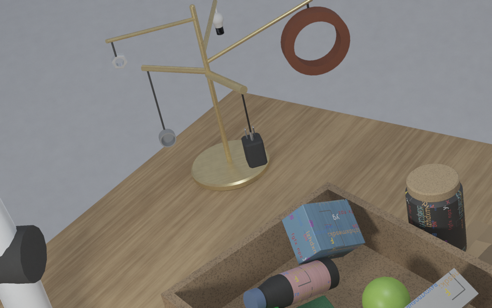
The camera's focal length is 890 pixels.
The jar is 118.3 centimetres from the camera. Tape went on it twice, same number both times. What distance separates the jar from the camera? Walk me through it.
Depth ≈ 118.3 cm (given)
So the depth is 118.3 cm.
